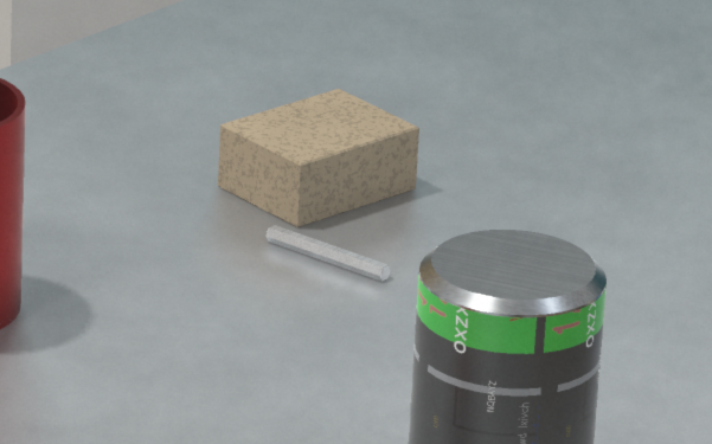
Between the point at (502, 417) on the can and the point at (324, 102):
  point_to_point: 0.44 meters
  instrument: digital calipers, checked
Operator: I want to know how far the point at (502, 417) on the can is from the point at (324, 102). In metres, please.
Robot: The point at (502, 417) on the can and the point at (324, 102) are 0.44 meters apart.
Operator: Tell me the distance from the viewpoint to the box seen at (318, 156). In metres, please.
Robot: The camera sees the box seen at (318, 156) at a depth of 2.29 meters.
